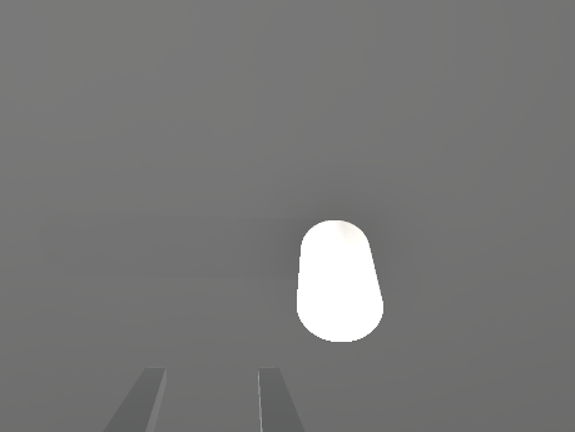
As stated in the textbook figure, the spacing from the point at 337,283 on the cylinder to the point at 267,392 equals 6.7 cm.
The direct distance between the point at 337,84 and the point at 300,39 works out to 2.6 cm.
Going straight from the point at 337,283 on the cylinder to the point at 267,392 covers 6.7 cm.
